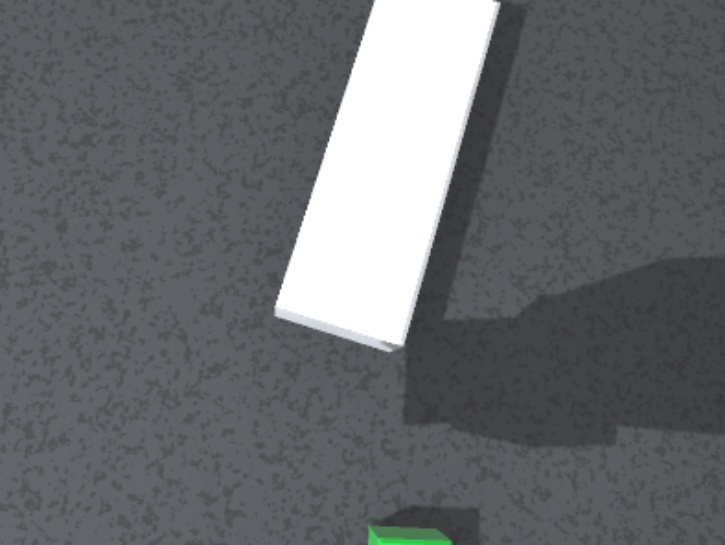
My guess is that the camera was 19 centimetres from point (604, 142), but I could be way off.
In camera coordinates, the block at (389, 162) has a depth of 19.5 centimetres.
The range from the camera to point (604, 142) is 23.4 centimetres.
